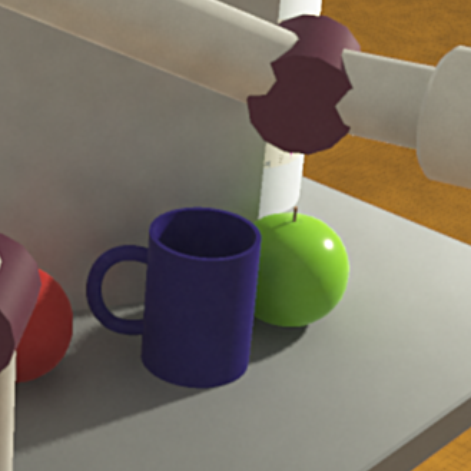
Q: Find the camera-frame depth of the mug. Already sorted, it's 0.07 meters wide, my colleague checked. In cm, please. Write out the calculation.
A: True span ≈ 7.0 cm (from the question)
Edges: (86, 286), (254, 303)
Span in the image = √((254 − 86)² + (303 − 286)²) = 169 px
Focal length ≈ 1680 px
Distance from the camera = focal length × true span ÷ span in the image = 1680 × 7.0 ÷ 169 = 69.6 cm
